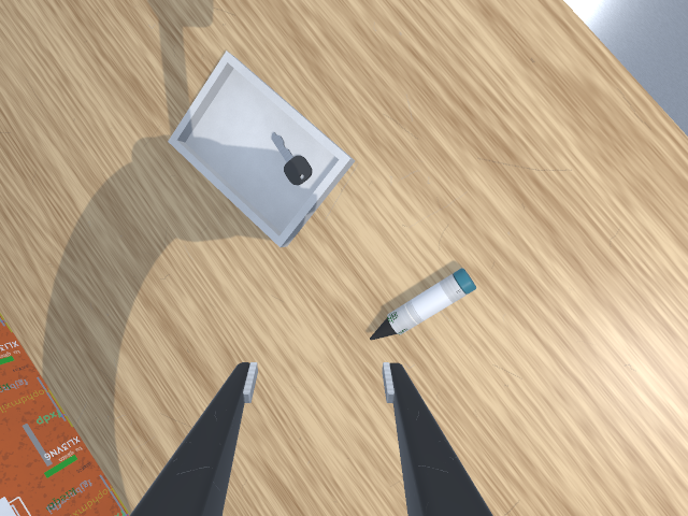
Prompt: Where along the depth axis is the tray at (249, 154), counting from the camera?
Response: about 35 centimetres

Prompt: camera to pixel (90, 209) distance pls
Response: about 40.6 centimetres

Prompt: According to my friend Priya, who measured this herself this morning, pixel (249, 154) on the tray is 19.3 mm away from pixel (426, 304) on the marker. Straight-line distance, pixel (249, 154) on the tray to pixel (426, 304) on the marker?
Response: 19.3 mm can't be right. It looks like about 19.3 centimetres.

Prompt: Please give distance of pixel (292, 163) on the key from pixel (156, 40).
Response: about 17.7 centimetres

